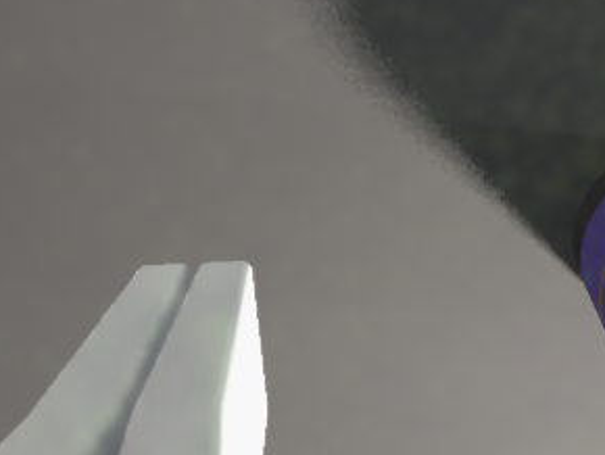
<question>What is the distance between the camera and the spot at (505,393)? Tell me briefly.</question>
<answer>Estimated at 12.8 inches.</answer>
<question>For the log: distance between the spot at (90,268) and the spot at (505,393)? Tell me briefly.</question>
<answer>roughly 5.5 inches</answer>
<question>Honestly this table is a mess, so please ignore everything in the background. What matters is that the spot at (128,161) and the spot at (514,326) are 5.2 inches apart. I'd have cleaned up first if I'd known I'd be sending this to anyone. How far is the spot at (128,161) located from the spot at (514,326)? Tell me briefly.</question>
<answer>Based on your figure, 5.2 inches.</answer>
